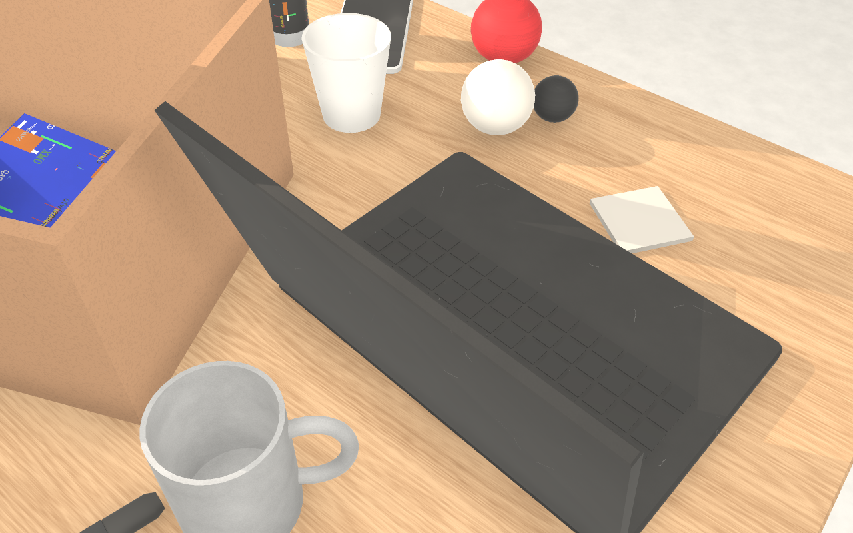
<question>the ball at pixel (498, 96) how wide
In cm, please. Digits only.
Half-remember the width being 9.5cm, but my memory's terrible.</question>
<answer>6.4</answer>
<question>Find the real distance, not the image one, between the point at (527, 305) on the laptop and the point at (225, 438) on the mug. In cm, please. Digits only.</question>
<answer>23</answer>
